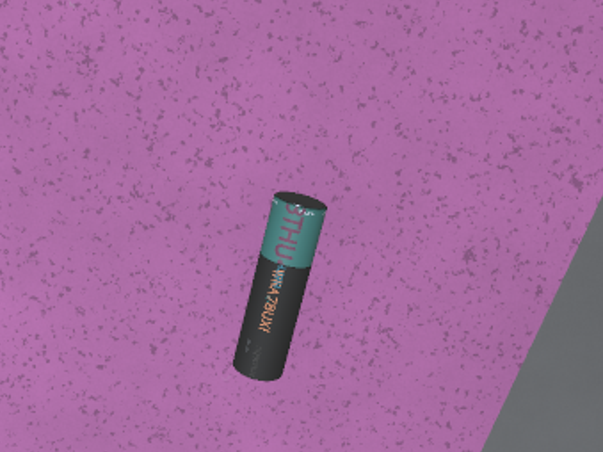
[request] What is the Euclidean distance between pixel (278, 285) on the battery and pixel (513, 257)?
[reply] Somewhere around 66 millimetres.
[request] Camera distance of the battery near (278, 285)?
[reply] About 191 millimetres from the camera.
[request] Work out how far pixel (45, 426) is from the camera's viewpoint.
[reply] Maybe 219 millimetres.
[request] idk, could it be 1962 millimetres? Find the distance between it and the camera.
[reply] Estimated at 219 millimetres.
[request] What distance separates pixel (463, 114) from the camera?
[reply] The camera is 193 millimetres from pixel (463, 114).
